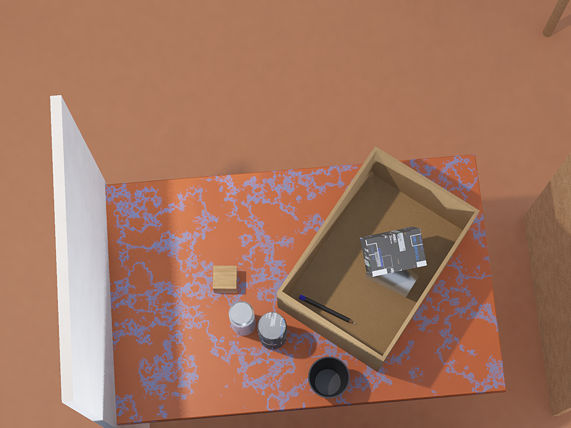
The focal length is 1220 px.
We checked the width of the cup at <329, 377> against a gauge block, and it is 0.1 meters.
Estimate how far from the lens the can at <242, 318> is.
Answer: 2.9 meters
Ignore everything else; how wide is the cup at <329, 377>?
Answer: 0.1 meters
